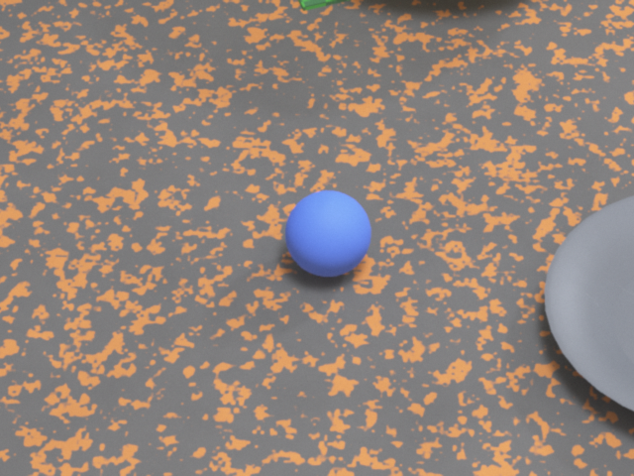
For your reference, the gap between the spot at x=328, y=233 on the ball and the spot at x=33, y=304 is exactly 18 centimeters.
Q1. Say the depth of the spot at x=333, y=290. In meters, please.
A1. 1.115

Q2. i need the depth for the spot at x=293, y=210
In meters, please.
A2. 1.105

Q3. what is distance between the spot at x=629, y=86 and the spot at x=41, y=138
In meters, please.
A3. 0.383

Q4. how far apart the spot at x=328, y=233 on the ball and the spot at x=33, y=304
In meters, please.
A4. 0.18

